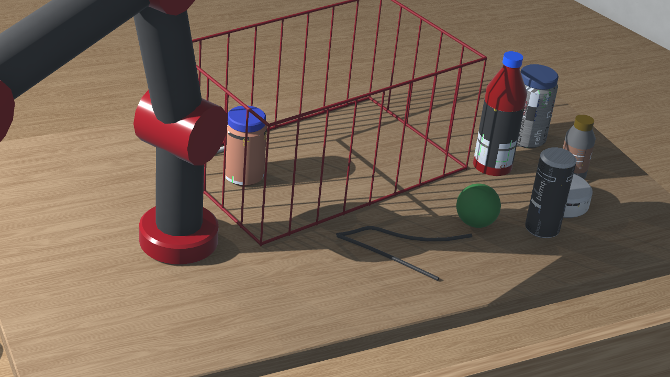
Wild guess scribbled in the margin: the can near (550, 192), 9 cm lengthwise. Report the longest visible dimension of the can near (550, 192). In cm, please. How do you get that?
Depth ≈ 179.0 cm
Opposite edges: (539, 237), (560, 148)
Size in the image = √((560 − 539)² + (237 − 148)²) = 91 px
Focal length ≈ 1210 px
True size = depth × size in the image / focal length = 179.0 × 91 / 1210 = 13.5 cm
